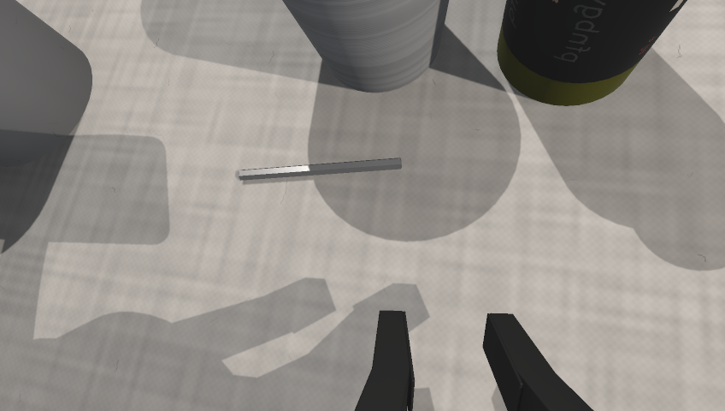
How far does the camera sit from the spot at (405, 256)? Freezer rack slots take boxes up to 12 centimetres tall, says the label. roughly 14.2 centimetres
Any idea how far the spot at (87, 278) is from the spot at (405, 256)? roughly 13.3 centimetres
